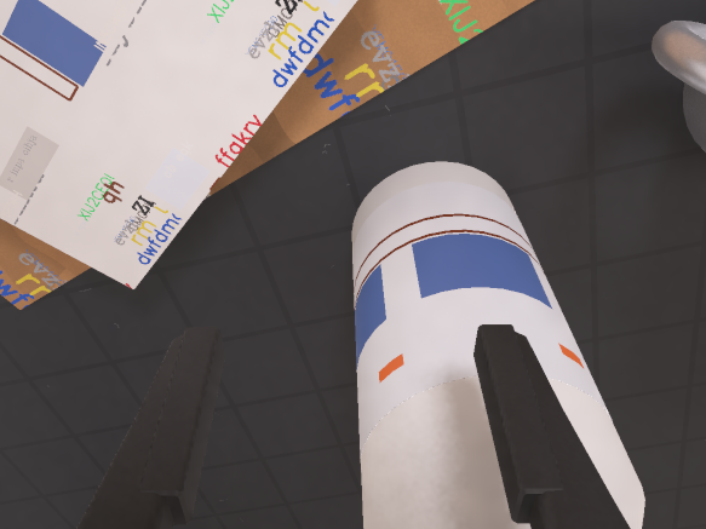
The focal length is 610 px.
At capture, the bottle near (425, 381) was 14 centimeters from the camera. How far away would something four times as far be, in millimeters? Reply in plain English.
It works out to 560 millimeters.
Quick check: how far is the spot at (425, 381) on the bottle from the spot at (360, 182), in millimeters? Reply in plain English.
101 millimeters
